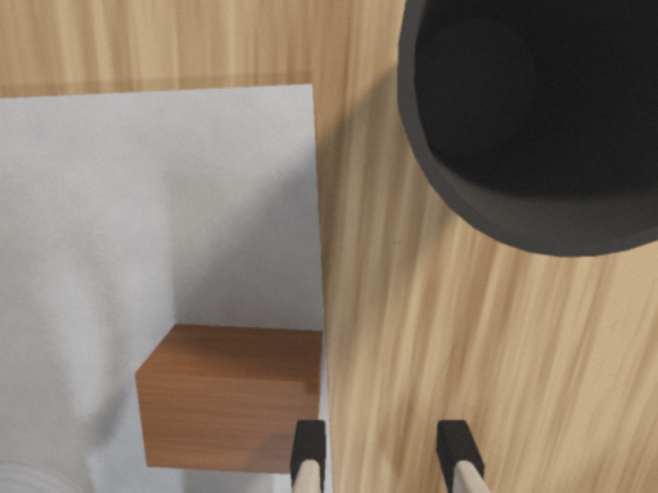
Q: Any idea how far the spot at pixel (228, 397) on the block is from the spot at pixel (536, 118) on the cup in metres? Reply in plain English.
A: Just about 0.147 m.
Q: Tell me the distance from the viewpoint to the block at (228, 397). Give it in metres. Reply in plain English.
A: Estimated at 0.141 m.
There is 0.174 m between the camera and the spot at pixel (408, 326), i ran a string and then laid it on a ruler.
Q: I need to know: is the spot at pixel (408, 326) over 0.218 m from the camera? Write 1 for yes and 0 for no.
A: 0
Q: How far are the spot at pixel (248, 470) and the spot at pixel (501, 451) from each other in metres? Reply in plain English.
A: I get 0.125 m.
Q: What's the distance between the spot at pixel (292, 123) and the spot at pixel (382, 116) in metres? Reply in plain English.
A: It comes to 0.034 m.
